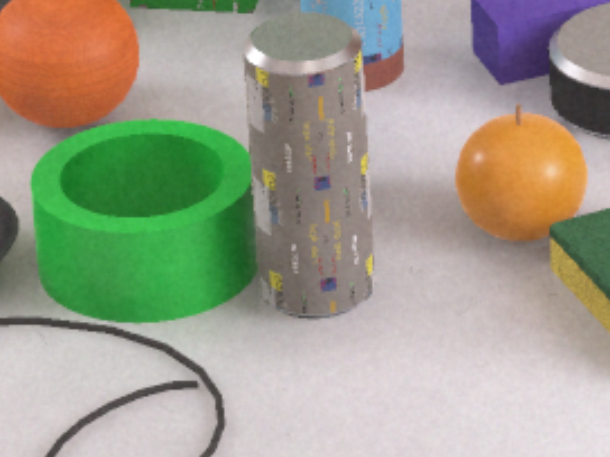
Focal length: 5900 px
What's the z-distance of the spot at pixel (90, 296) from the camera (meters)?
2.68

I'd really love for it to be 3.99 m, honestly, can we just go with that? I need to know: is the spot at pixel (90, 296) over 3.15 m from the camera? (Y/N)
N.

